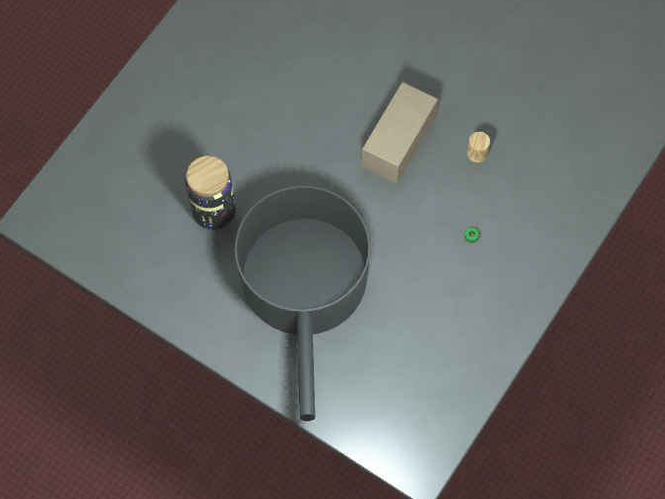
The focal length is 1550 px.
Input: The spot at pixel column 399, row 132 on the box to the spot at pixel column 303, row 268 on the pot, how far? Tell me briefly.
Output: Close to 0.26 m.
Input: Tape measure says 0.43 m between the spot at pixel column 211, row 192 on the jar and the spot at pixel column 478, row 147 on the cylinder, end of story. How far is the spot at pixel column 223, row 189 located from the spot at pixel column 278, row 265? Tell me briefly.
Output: 0.16 m
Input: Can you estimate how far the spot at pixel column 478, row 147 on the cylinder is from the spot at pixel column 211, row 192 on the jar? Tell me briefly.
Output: It comes to 0.43 m.
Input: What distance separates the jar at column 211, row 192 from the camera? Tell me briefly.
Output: 2.27 m from the camera.
